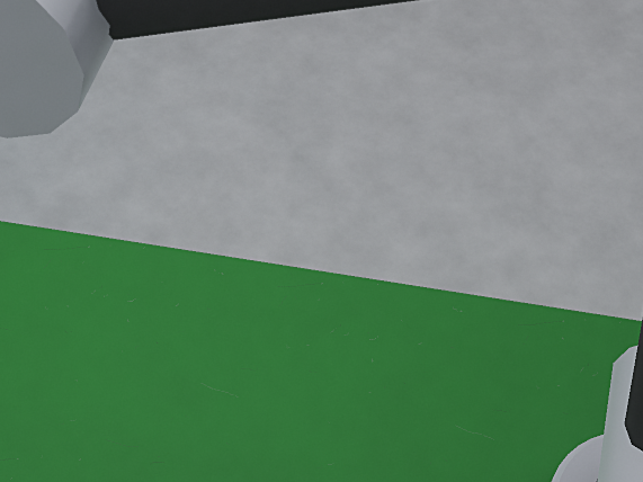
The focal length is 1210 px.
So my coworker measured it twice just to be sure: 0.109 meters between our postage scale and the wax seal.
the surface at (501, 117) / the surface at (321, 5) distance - 1.545 meters.
